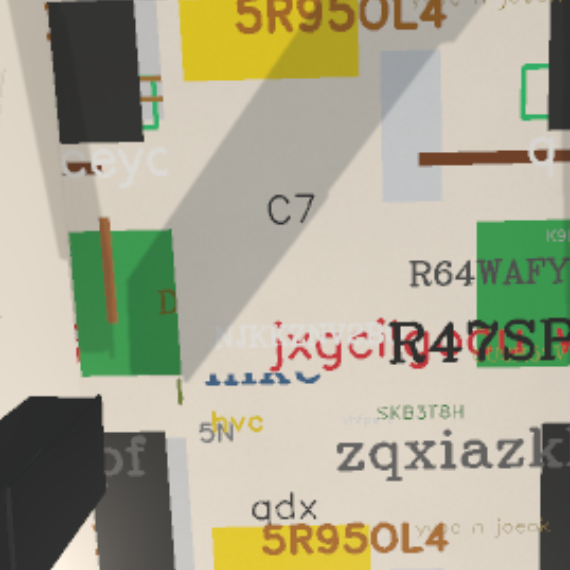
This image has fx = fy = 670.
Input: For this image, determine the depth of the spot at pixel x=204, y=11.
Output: About 115 millimetres from the camera.
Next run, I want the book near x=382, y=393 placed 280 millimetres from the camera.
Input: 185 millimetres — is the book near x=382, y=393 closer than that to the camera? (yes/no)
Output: Yes.
